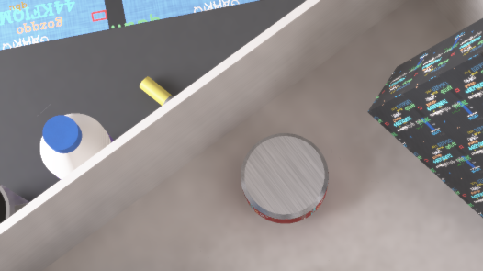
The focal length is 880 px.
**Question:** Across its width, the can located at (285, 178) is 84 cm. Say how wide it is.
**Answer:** I think there's been a mix-up: it looks like 84 millimetres, not 84 cm.

